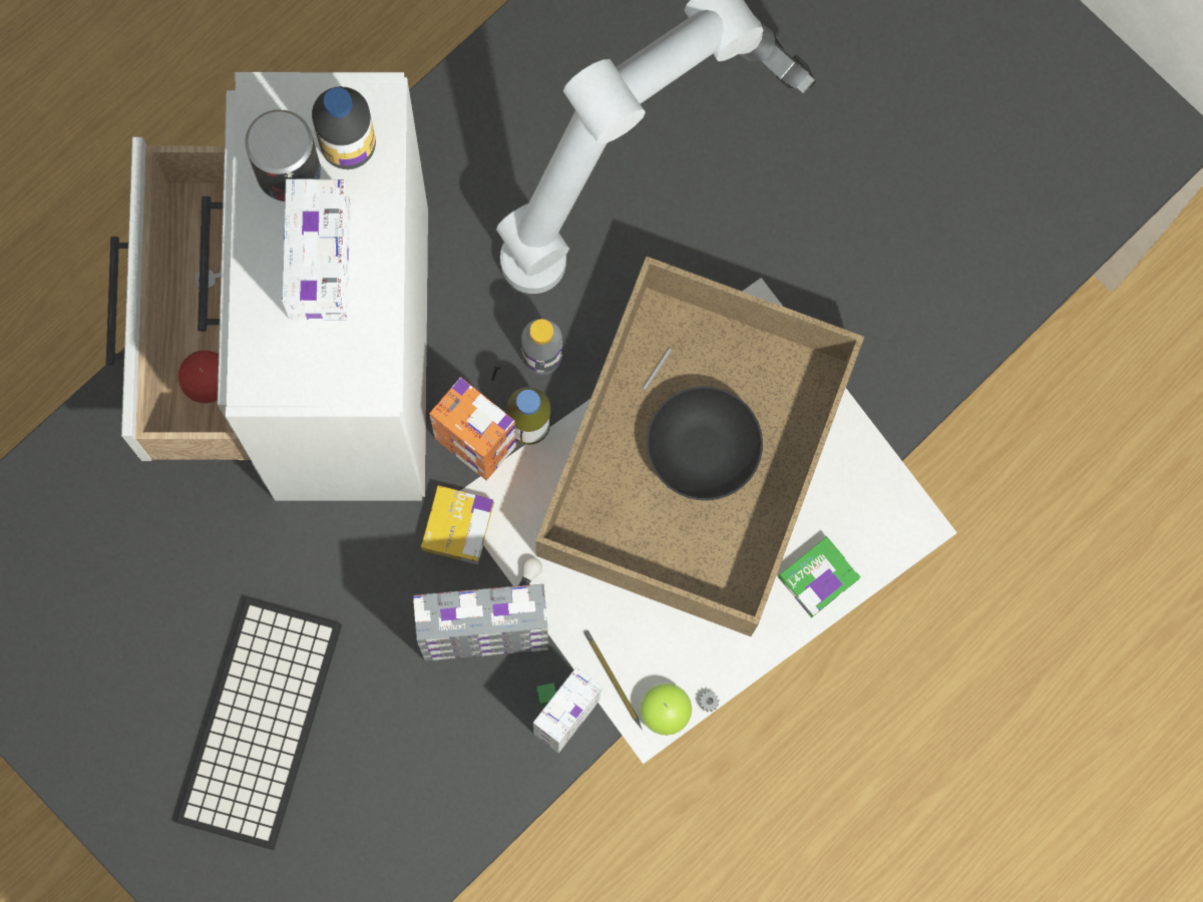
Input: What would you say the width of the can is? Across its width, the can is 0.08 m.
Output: 0.08 m
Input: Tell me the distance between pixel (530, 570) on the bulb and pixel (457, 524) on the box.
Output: 0.13 m
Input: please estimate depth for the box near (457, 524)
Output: 3.67 m
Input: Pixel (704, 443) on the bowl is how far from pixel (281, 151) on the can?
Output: 0.92 m
